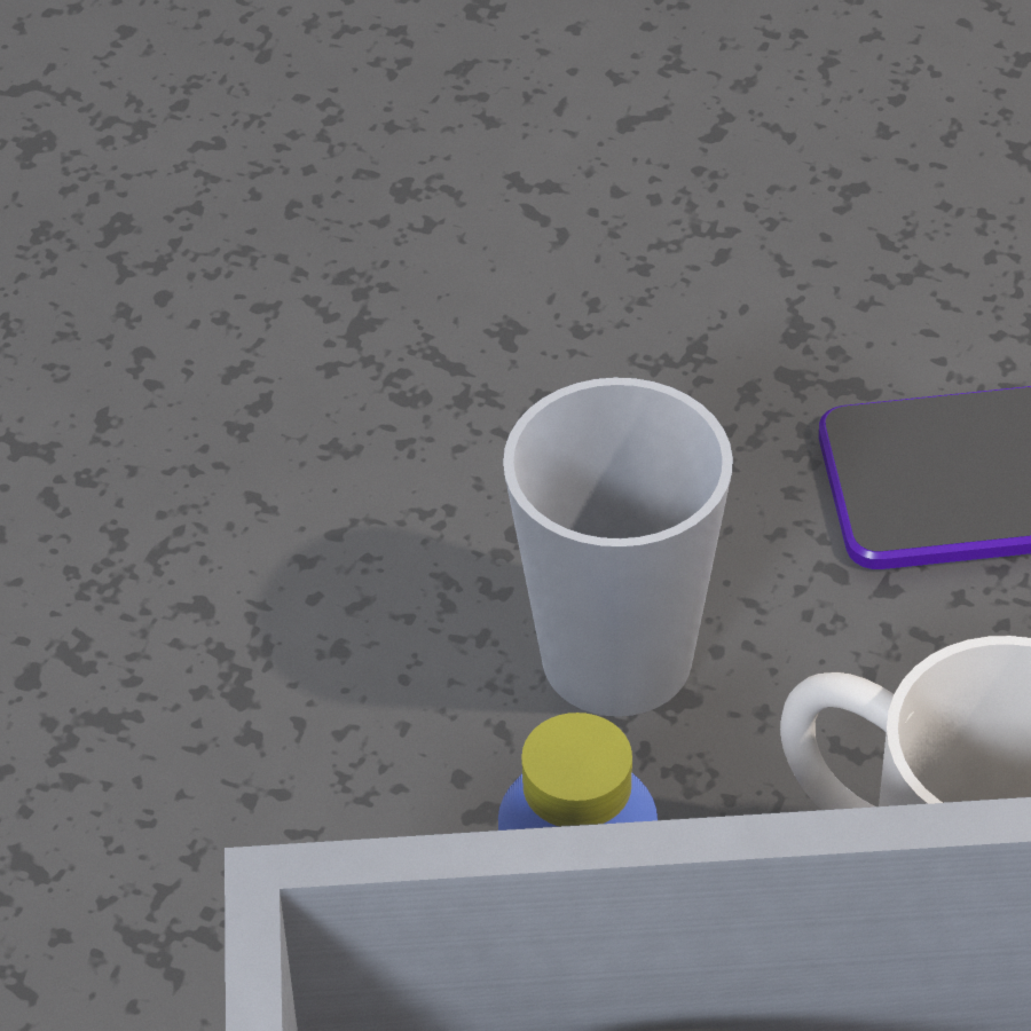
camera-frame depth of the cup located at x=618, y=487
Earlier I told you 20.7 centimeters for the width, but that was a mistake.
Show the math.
Physical size ≈ 6.1 cm
Opposite edges: (522, 565), (719, 526)
Size in the image = √((719 − 522)² + (565 − 526)²) = 201 px
Focal length ≈ 3320 px
Distance = focal length × physical size / size in the image = 3320 × 6.1 / 201 = 100.8 cm
